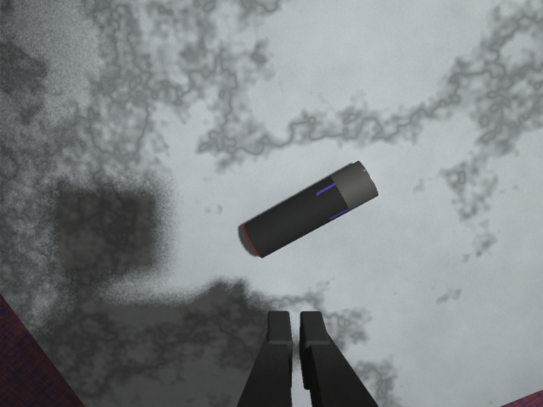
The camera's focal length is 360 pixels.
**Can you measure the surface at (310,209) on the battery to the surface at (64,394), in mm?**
Approximately 207 millimetres.

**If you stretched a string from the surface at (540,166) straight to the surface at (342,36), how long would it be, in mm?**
approx 126 millimetres

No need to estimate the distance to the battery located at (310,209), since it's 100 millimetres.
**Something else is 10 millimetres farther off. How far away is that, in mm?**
It works out to 110 millimetres.

